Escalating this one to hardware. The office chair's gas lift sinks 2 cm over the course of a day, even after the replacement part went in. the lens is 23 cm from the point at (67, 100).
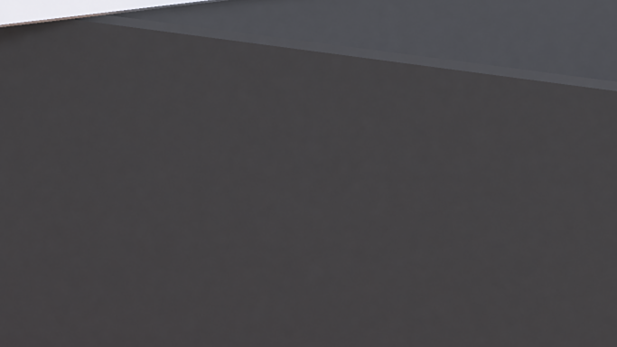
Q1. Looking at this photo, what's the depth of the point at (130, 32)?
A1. 22 cm

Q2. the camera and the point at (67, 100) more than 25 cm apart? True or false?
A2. false

